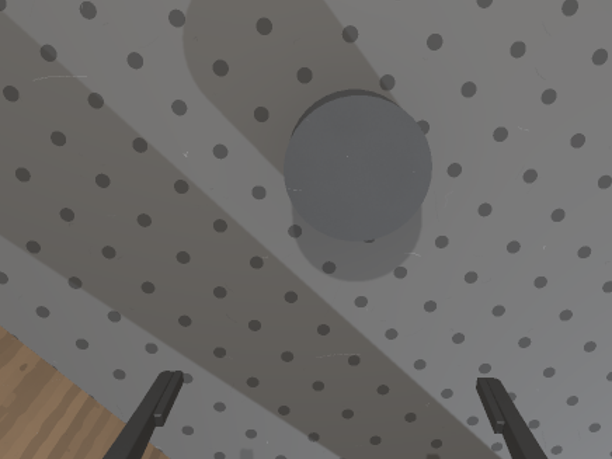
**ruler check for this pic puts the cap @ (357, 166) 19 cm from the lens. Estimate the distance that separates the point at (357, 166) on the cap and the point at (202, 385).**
Approximately 14.9 cm.

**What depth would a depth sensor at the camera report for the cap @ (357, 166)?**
19 cm.

